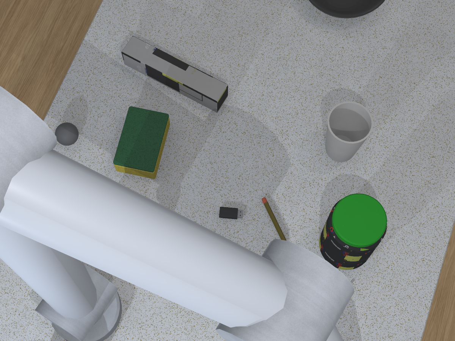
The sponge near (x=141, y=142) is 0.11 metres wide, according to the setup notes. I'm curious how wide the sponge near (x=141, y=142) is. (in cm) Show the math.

Physical size ≈ 11.0 cm (as stated)
No estimate is needed, so the answer is 11.0 cm.
